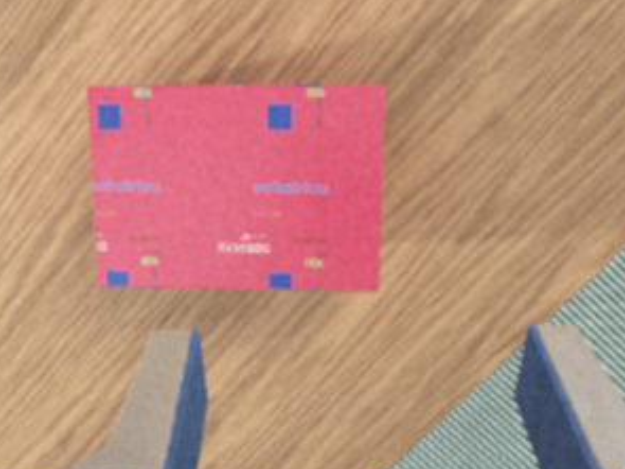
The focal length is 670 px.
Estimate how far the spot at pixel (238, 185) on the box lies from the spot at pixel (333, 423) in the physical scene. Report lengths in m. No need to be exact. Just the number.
0.19
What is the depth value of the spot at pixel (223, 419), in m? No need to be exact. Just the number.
0.42
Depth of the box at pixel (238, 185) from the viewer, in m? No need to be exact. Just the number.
0.29
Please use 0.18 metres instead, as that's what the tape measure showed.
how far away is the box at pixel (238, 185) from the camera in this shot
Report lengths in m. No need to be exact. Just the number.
0.18
